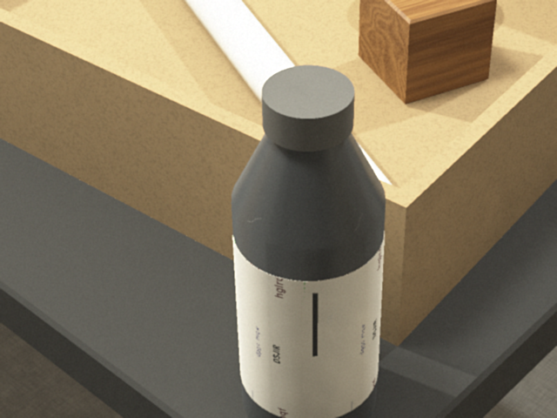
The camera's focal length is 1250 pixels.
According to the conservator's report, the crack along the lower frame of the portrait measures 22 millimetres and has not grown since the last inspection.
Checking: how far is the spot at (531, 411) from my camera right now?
About 1513 millimetres.

